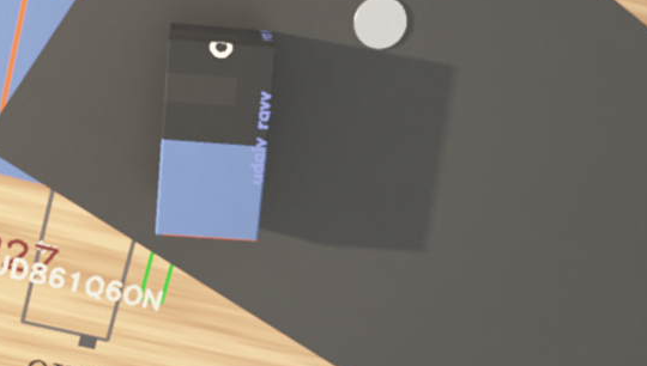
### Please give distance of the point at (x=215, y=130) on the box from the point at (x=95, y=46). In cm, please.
Around 7.5 centimetres

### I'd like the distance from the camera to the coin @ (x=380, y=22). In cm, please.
Around 43.4 centimetres

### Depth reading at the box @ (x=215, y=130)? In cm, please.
Around 40 centimetres

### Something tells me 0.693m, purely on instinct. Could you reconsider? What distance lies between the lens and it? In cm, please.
Around 40 centimetres

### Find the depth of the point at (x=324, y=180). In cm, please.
Around 45.9 centimetres

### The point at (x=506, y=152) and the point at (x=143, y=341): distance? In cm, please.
Around 20.8 centimetres

